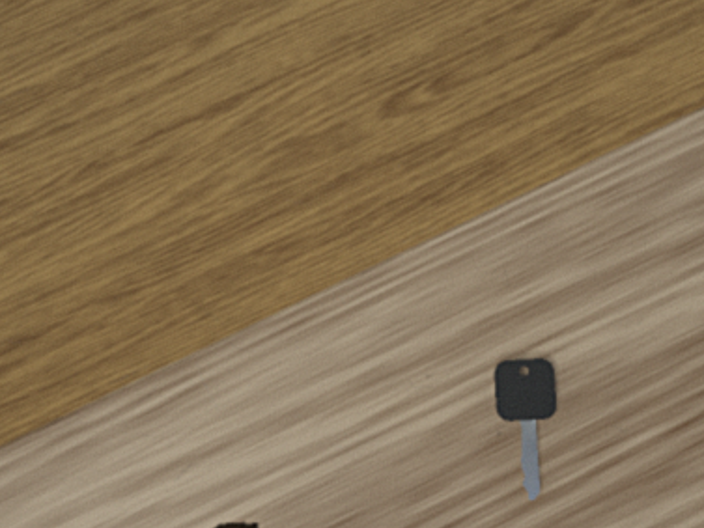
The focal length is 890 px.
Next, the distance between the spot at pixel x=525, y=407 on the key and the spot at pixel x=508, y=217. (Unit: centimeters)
~8.2 cm
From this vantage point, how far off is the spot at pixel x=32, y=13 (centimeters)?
~122.4 cm
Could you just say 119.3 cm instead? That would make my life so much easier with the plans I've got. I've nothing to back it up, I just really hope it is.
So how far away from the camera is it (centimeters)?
~122.4 cm
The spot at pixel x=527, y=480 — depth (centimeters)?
~36.4 cm
